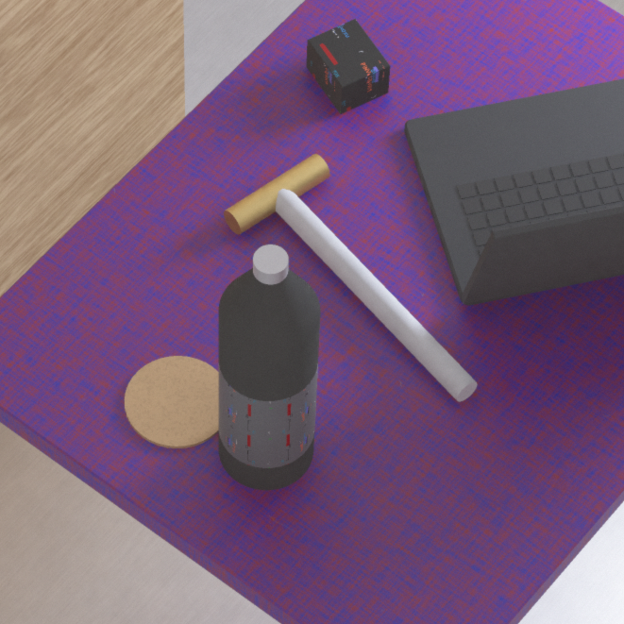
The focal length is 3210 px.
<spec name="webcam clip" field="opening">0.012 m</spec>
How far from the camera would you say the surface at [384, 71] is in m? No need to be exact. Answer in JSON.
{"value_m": 3.2}

